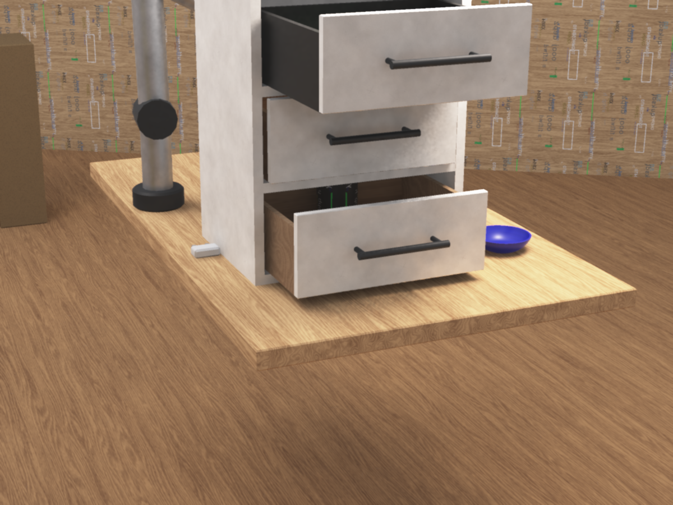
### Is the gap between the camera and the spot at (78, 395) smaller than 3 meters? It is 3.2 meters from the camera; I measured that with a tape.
no

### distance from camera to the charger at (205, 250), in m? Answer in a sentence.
The depth is 2.1 meters.

